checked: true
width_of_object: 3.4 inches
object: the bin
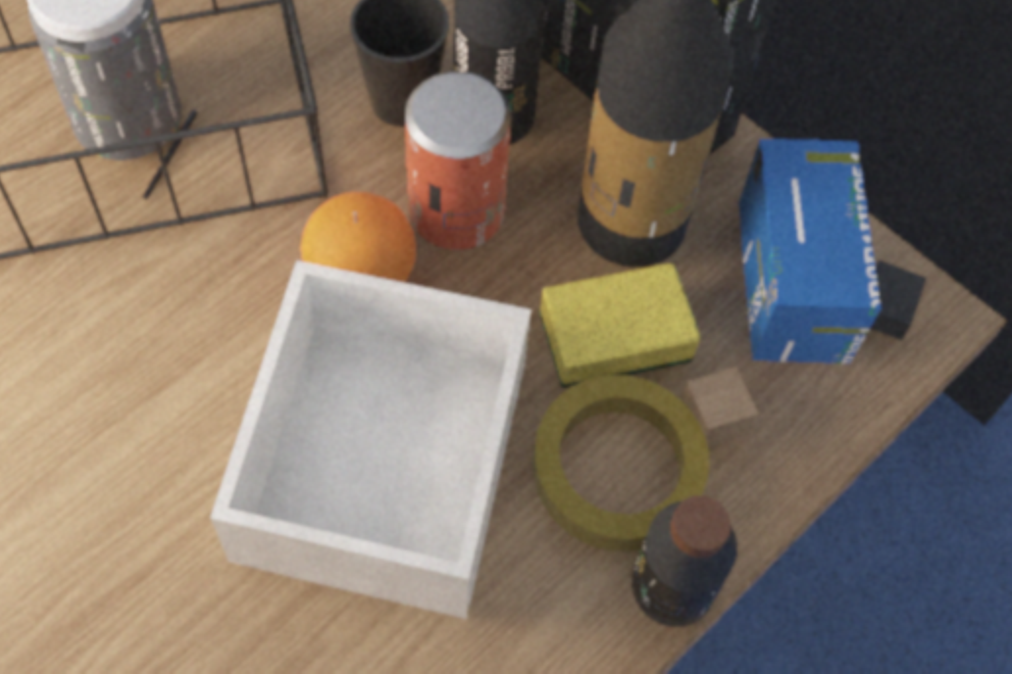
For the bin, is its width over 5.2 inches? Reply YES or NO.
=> NO
